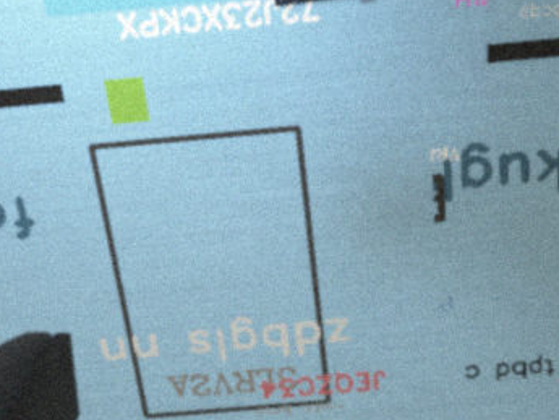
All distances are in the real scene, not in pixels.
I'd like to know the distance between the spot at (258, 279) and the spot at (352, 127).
3 inches
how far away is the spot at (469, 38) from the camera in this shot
11 inches
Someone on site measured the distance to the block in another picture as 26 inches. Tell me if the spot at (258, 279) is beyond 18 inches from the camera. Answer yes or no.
no
